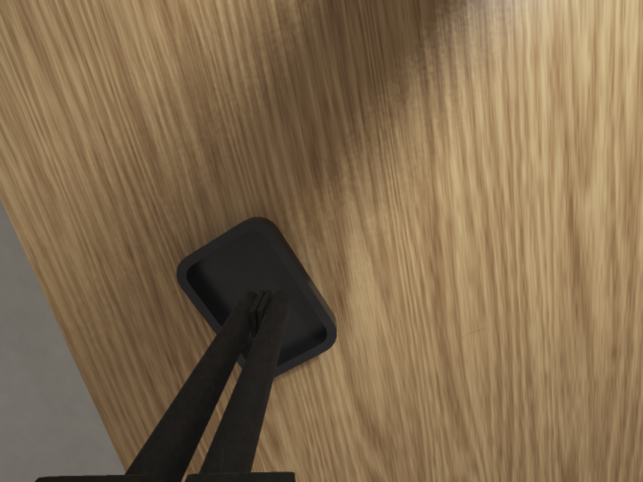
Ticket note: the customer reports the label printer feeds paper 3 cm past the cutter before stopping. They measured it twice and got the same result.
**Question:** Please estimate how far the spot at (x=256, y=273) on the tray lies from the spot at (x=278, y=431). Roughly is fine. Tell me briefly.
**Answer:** 15 cm or so.

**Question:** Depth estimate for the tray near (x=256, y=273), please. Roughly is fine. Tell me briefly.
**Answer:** 22 cm.

